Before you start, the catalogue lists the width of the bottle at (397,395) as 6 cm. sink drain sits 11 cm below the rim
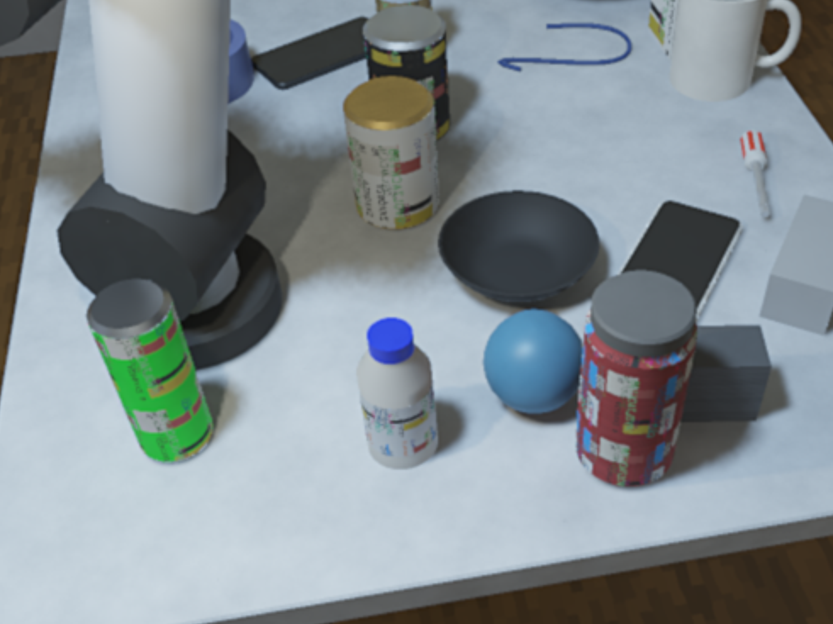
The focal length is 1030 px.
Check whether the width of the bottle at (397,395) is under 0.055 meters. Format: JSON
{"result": false}
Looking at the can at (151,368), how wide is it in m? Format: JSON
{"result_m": 0.064}
